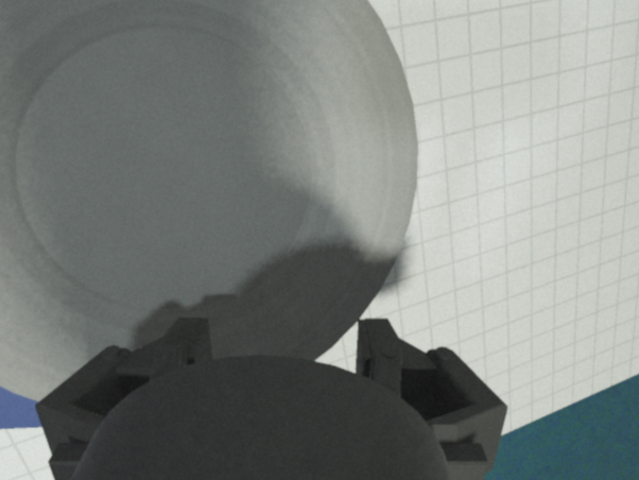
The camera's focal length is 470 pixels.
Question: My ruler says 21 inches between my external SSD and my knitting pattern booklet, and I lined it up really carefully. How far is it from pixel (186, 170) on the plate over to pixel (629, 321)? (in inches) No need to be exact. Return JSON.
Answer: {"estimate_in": 10}

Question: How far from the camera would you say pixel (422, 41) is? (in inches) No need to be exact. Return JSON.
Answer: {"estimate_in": 7}

